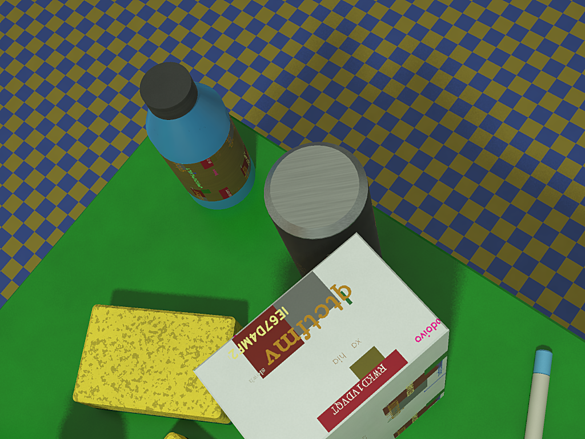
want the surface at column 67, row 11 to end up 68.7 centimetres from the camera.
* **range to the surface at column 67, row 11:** 181.1 centimetres
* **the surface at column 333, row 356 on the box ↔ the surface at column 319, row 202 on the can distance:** 9.4 centimetres
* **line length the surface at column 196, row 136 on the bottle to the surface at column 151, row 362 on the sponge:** 13.8 centimetres
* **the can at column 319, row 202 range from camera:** 38.9 centimetres
